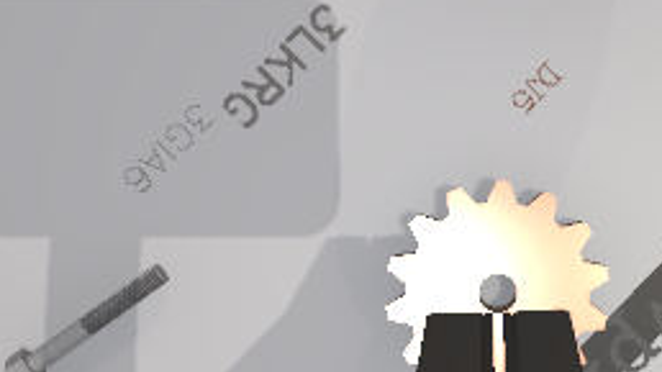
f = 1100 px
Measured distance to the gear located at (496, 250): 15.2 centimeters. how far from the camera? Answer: 15.2 centimeters.
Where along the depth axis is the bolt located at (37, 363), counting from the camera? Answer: Approximately 16.6 centimeters.
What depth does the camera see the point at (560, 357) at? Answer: Approximately 8.8 centimeters.
